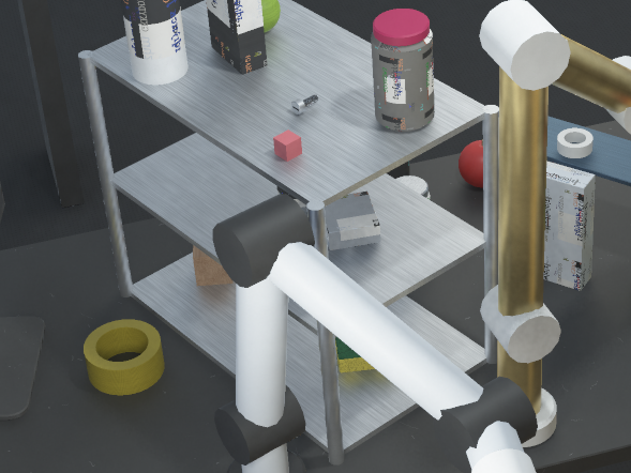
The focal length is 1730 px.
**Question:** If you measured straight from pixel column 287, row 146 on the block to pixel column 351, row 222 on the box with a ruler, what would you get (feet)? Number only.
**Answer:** 0.8

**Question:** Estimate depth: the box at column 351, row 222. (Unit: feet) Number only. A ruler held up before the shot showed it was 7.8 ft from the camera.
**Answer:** 7.8

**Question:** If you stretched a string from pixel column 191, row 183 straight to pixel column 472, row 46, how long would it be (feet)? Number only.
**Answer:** 7

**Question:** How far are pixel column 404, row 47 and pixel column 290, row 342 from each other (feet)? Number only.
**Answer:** 1.9

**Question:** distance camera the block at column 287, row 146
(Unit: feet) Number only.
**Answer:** 7.1

